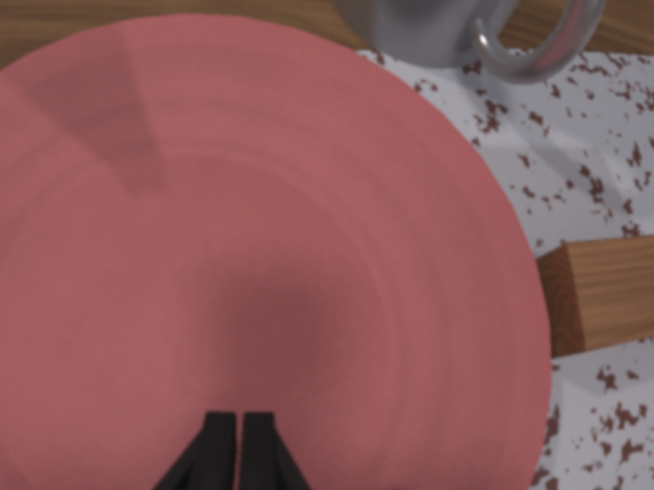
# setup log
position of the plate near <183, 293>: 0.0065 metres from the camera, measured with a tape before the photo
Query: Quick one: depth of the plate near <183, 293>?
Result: About 0.141 metres, going by the photo. Is 0.0065 metres a typo?
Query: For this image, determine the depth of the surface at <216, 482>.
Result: Looks like 0.063 metres.
